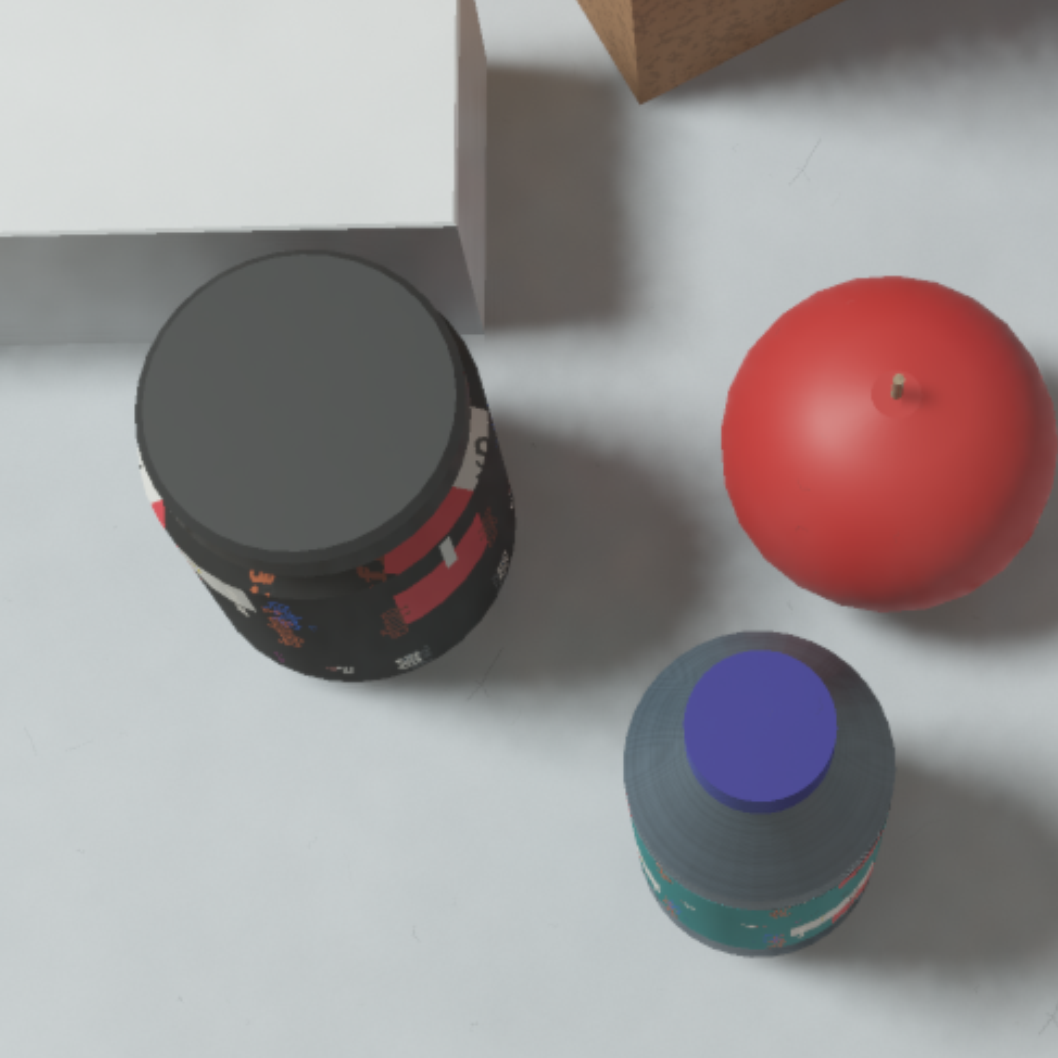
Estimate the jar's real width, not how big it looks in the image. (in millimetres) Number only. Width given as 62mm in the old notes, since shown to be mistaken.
75
